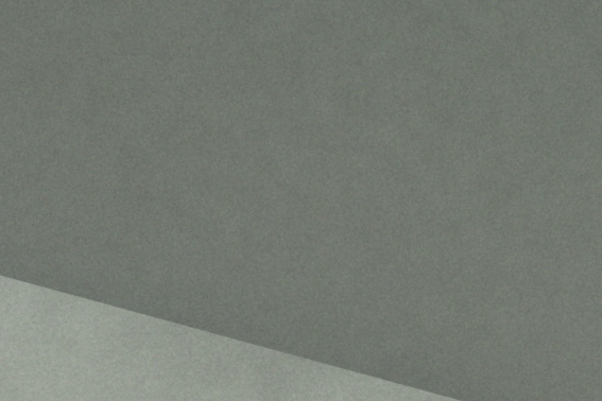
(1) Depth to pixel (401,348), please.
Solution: approximately 15 inches
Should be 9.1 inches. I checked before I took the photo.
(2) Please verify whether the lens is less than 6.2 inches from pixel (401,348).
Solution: no
